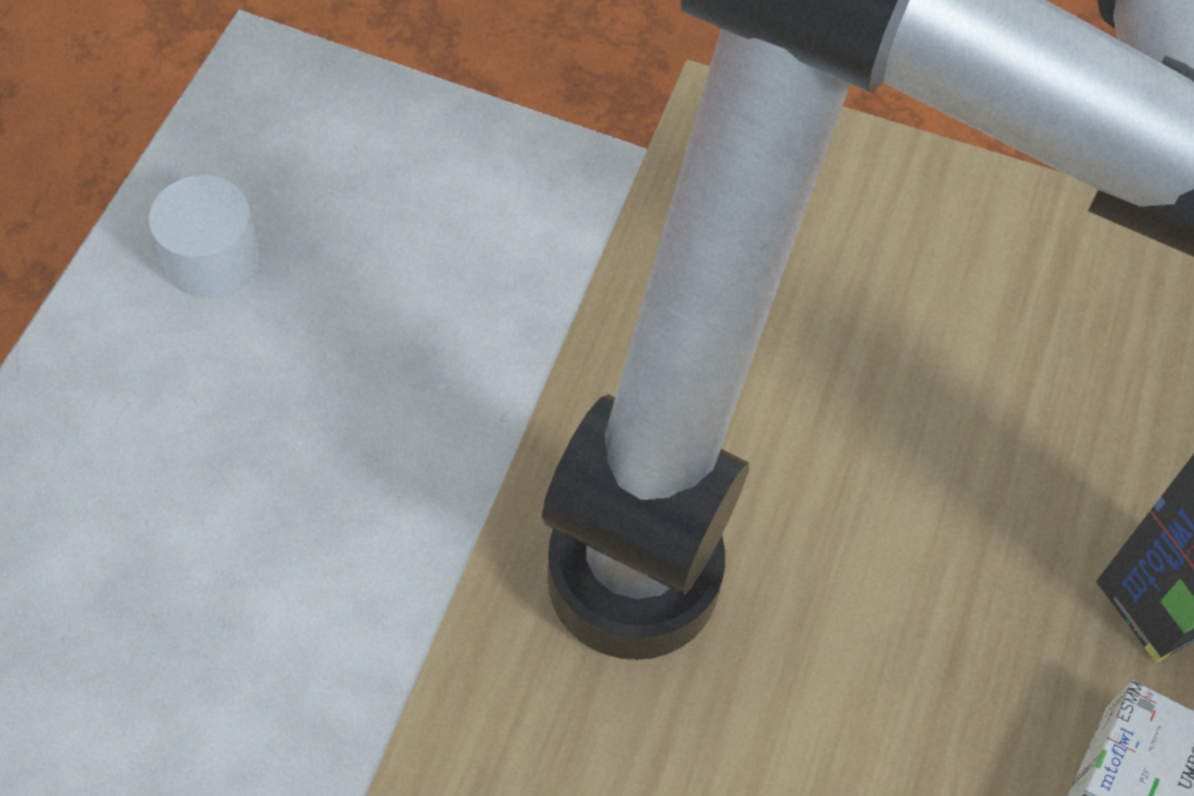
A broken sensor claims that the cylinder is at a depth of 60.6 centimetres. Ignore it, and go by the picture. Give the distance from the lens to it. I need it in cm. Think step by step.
Actual size ≈ 4.6 cm
Edge pixels: (157, 248), (251, 224)
Size in the image = √((251 − 157)² + (248 − 224)²) = 97 px
Focal length ≈ 1670 px
Depth = focal length × actual size ÷ size in the image = 1670 × 4.6 ÷ 97 = 79.2 cm
